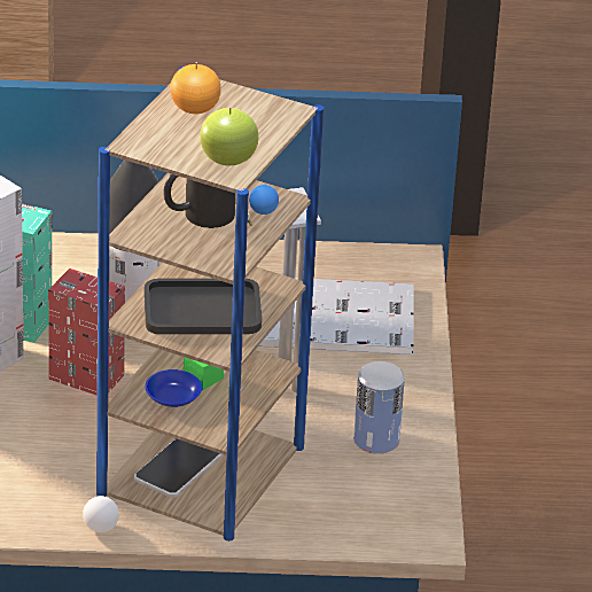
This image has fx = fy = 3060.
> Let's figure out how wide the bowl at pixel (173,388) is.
0.08m
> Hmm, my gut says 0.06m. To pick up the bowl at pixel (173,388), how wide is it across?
0.08m
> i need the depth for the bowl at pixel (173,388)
4.22m
